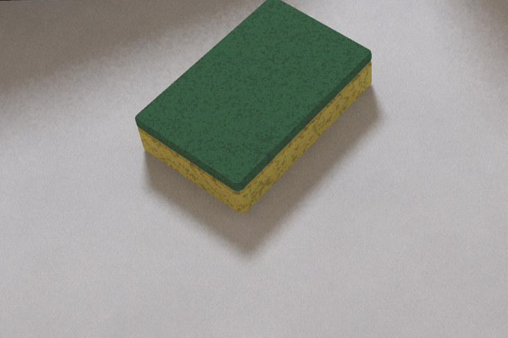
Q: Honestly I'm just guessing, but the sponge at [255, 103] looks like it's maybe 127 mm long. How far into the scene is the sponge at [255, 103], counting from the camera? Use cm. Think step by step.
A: Real size: about 10.5 cm
Edge pixels: (181, 173), (326, 25)
Size in the image = sqrt((326 - 181)^2 + (173 - 25)^2) = 207 px
Focal length: about 1030 px
Distance = focal length * real size / size in the image = 1030 * 10.5 / 207 = 52.2 cm
